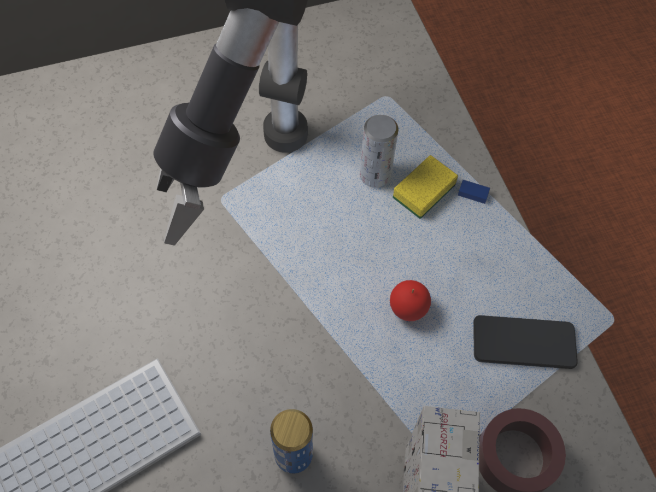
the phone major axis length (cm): 15.2
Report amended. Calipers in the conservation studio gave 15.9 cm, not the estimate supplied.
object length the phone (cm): 15.9
